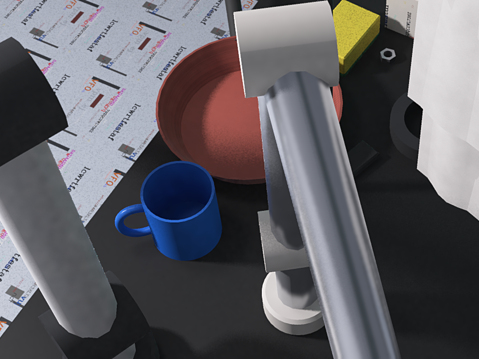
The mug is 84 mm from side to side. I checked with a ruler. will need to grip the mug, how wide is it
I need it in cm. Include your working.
Physical span = 8.4 cm (your figure)
No estimate is needed, so the answer is 8.4 cm.
